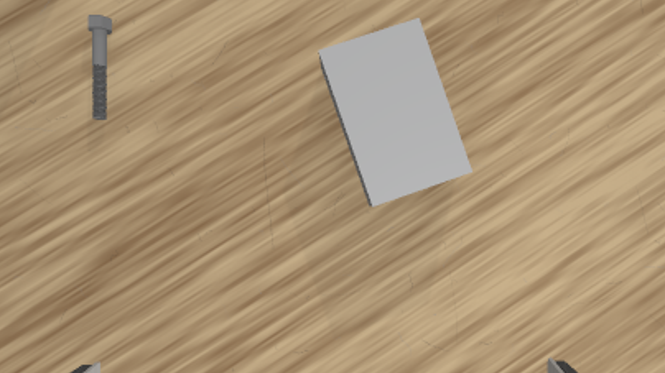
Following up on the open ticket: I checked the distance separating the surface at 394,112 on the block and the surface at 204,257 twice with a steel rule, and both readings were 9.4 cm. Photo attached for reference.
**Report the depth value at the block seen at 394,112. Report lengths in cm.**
About 16.8 cm

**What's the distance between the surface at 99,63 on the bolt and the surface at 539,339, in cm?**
About 20.6 cm

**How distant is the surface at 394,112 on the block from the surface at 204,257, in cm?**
9.4 cm

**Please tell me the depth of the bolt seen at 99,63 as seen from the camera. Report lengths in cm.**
About 19 cm

